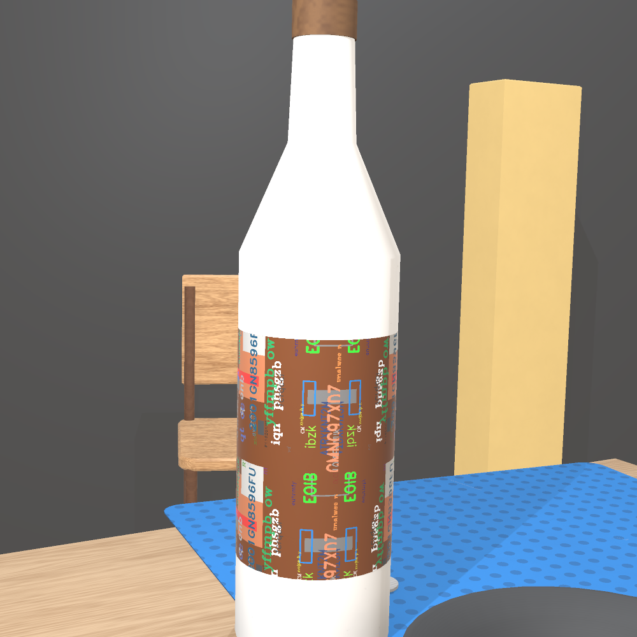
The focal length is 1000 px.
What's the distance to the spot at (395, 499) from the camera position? 70.3 centimeters
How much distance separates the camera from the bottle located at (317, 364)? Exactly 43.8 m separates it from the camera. Roughly 43.8 centimeters. The 43.8 m figure must have the wrong number or unit.
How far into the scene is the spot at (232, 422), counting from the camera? 265.3 centimeters
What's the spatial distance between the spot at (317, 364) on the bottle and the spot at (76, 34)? 245.2 centimeters
